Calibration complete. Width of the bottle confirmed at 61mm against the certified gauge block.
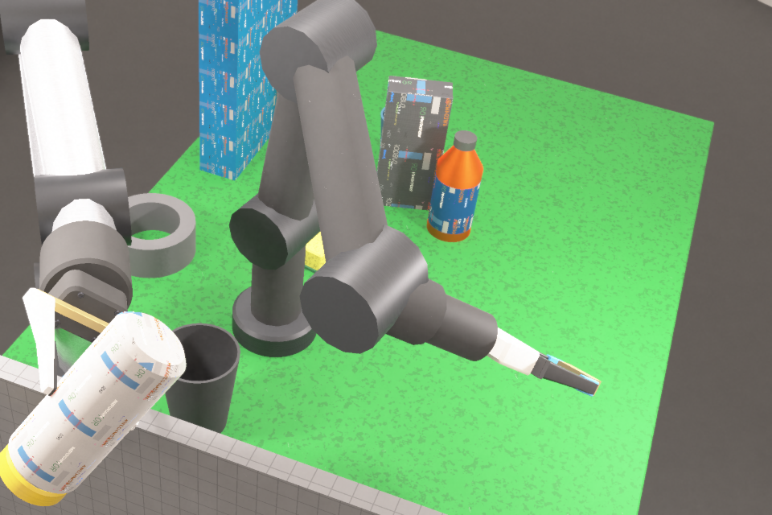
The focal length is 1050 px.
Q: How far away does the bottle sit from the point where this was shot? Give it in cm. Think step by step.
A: Actual size ≈ 6.1 cm, as given
Edge pixels: (434, 181), (478, 190)
Apparent size = √((478 − 434)² + (190 − 181)²) = 45 px
Depth = focal length × actual size / apparent size = 1050 × 6.1 / 45 = 142.3 cm
